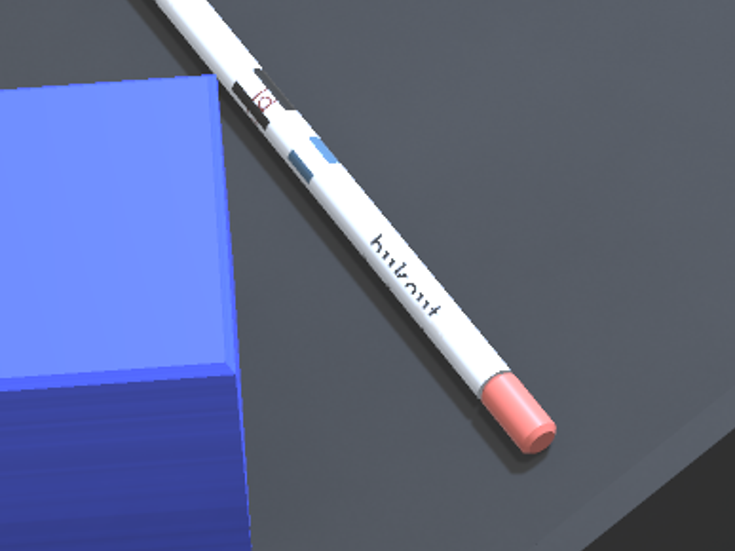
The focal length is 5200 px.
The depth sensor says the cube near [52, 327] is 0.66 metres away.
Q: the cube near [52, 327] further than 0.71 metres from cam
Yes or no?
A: No
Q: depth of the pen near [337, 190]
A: 0.72 metres
